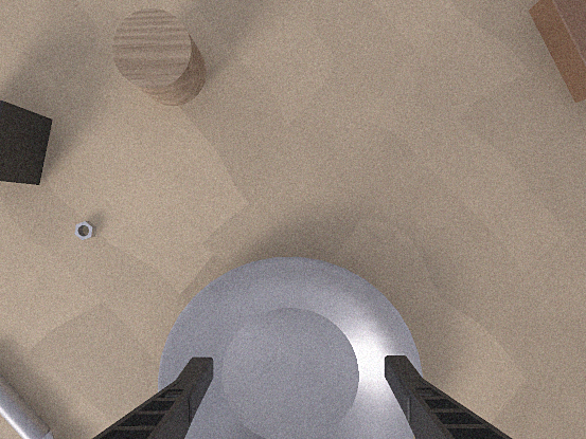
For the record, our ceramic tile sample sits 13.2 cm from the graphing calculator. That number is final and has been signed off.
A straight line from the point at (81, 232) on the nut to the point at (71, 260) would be 1.9 cm long.
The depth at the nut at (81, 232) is 22.7 cm.
